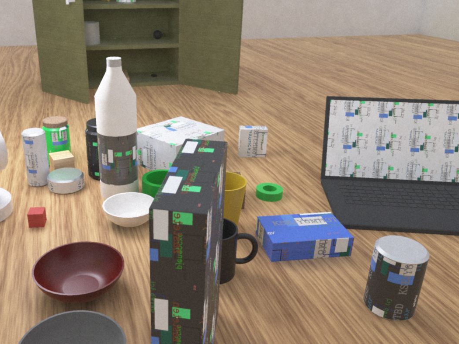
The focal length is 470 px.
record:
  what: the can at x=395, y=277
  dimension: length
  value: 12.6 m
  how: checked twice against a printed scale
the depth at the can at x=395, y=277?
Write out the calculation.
12.6 m can't be right, so I'll go by the picture.
True size ≈ 12.6 cm
Opposite edges: (385, 318), (405, 237)
Apparent size = √((405 - 385)² + (318 - 237)²) = 83 px
Distance = focal length × true size / apparent size = 470 × 12.6 / 83 = 71.3 cm
